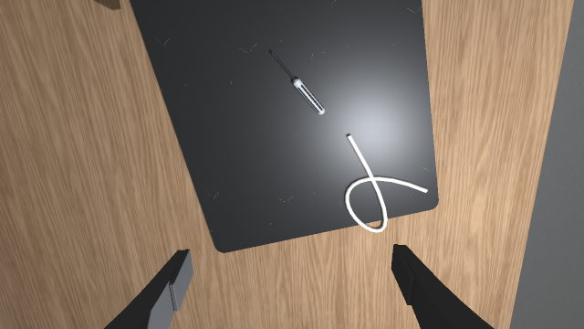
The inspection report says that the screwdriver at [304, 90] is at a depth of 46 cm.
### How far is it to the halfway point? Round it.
23 cm.

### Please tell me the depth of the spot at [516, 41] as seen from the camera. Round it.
~46 cm.

